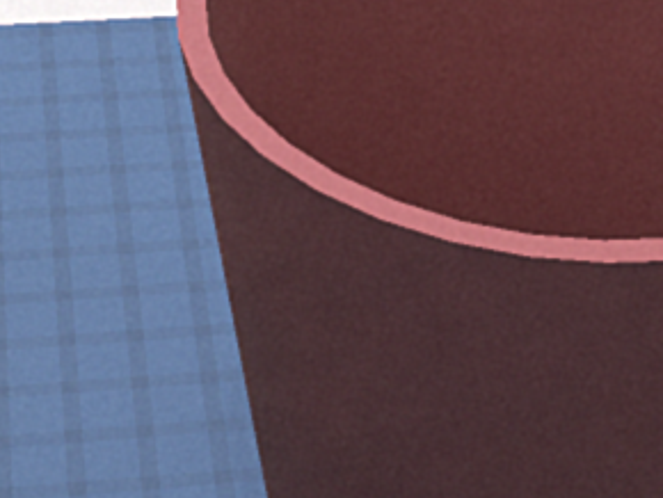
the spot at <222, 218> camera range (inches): 8.6
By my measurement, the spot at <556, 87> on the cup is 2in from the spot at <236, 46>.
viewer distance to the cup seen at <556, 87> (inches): 10.6
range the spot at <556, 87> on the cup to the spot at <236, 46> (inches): 2
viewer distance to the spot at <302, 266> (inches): 8.3
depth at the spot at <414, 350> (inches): 8.2
